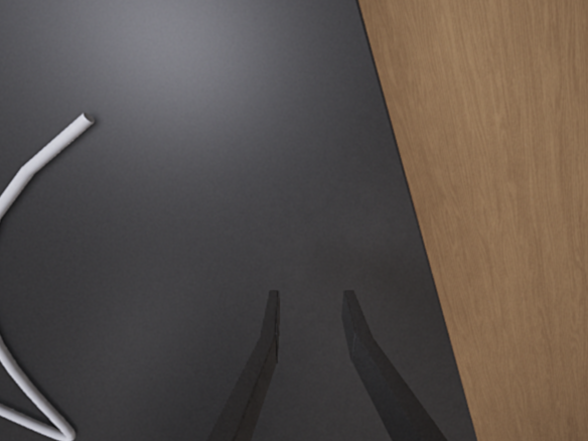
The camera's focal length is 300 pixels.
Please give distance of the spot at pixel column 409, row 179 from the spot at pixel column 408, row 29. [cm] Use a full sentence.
A straight line from the spot at pixel column 409, row 179 to the spot at pixel column 408, row 29 would be 46.3cm long.
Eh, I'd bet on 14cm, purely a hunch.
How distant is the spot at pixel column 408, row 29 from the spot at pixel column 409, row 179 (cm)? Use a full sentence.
The straight-line distance between the spot at pixel column 409, row 179 and the spot at pixel column 408, row 29 is 46.3cm.
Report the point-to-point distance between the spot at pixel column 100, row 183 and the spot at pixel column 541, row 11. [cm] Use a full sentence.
A straight line from the spot at pixel column 100, row 183 to the spot at pixel column 541, row 11 would be 118.5cm long.
